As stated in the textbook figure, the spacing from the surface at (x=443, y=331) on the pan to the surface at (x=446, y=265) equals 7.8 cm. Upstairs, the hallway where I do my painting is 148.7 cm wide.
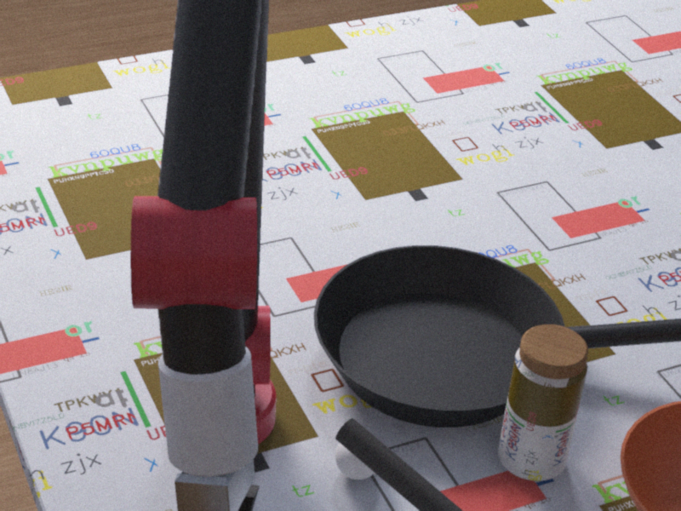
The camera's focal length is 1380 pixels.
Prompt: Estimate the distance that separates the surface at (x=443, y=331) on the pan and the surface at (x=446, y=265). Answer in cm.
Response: 7.8 cm

